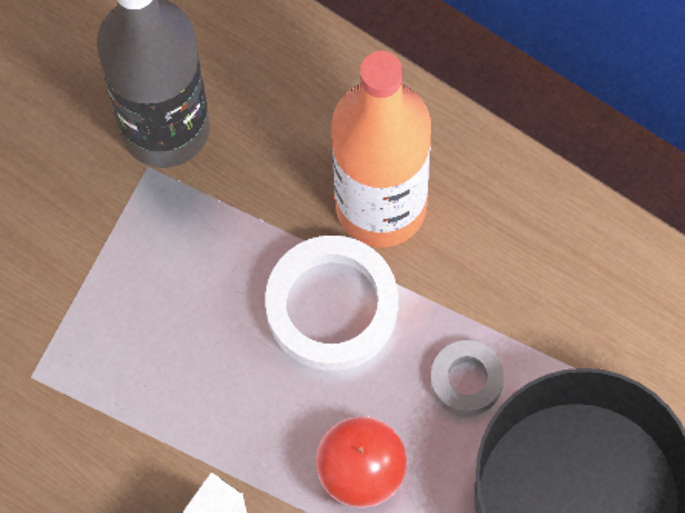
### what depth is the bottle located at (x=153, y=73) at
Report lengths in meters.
About 1.98 m.

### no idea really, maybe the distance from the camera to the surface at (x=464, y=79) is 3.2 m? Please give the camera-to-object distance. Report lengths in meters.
The camera is 3.01 m from the surface at (x=464, y=79).

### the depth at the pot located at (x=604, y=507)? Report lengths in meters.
2.08 m, roughly.

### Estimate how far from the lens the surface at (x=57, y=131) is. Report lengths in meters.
The depth is 2.18 m.

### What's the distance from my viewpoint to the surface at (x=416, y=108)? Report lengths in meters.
Somewhere near 1.96 m.

